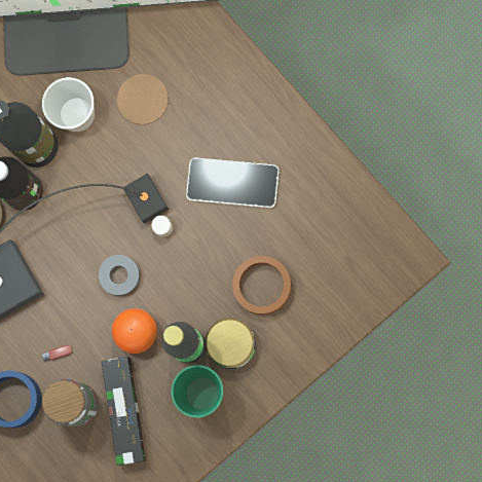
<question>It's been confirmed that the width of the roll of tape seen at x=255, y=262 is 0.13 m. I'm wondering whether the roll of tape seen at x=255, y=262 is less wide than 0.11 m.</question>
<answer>nope</answer>
